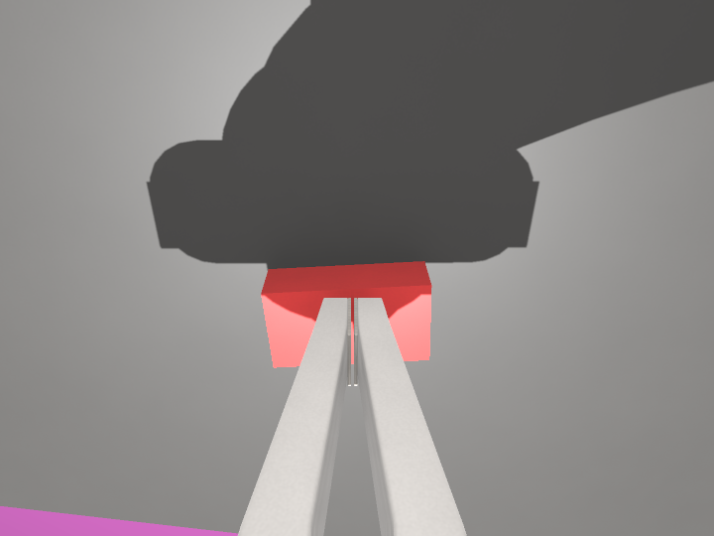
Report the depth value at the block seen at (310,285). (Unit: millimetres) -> 176
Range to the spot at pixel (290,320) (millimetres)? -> 178
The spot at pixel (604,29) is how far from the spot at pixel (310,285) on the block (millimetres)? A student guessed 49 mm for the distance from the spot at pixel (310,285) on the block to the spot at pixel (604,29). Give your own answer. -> 126
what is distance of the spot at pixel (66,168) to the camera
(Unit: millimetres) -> 168
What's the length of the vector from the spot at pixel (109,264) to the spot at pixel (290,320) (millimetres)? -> 74
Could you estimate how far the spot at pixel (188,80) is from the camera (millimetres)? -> 155
